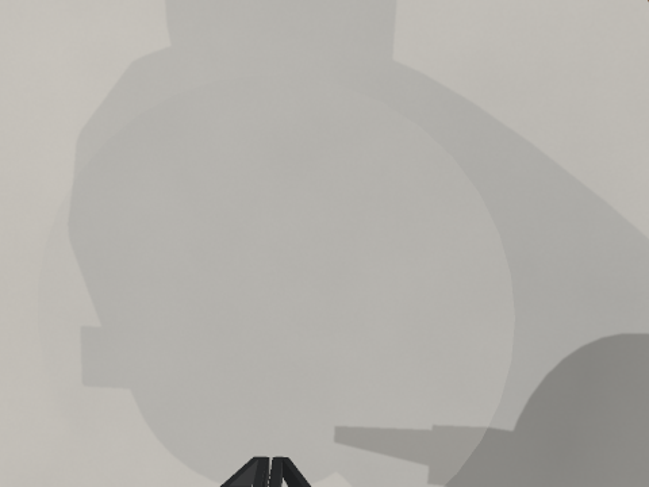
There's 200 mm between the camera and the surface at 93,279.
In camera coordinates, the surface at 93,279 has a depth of 200 mm.
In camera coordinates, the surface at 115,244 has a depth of 198 mm.
